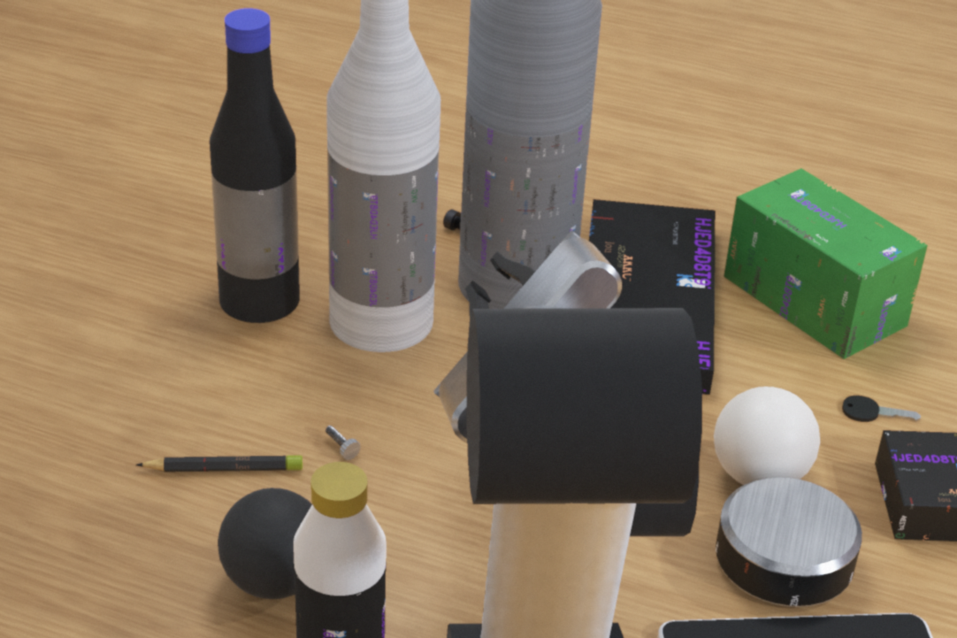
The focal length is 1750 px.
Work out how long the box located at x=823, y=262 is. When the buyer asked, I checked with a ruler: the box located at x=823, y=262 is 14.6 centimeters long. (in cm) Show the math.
Real size = 14.6 cm (from the question)
So the length is 14.6 cm.
